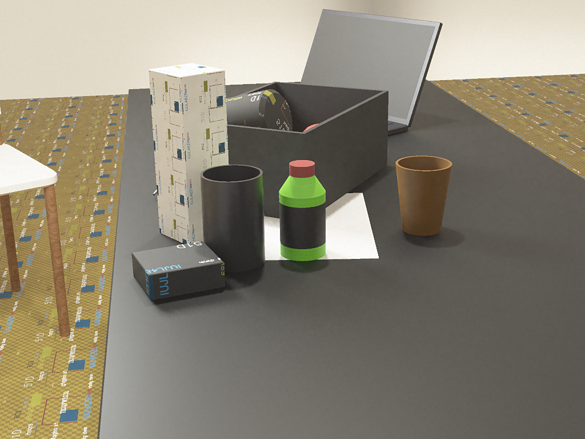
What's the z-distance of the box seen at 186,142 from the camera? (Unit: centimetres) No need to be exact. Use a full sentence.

The distance between the lens and the box seen at 186,142 is 108 cm.

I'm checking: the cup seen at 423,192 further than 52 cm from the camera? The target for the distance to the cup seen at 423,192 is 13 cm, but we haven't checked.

yes

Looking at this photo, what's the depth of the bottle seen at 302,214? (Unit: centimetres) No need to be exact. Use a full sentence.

The bottle seen at 302,214 has a depth from the camera of 105 cm.

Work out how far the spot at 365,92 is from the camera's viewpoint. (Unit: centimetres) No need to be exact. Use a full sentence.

The spot at 365,92 is at a depth of 142 cm.

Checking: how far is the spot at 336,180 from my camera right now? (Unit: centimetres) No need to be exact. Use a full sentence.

Seen from the camera, the spot at 336,180 lies at a depth of 127 cm.

